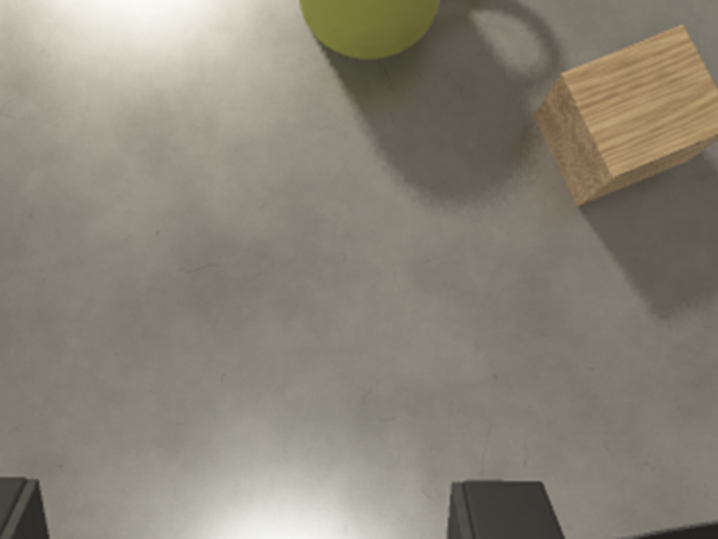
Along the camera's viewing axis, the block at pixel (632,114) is 0.39 m out.
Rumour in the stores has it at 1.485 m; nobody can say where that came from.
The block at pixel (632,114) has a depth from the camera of 0.39 m.
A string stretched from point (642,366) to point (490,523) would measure 0.389 m.
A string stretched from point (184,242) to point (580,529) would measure 0.258 m.
